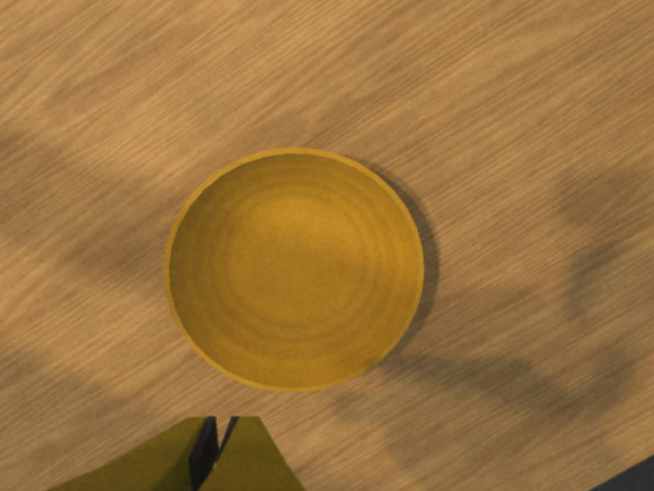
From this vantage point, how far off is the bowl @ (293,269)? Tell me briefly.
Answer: Maybe 30 centimetres.
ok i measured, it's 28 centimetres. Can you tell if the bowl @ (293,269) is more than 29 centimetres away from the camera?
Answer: No.
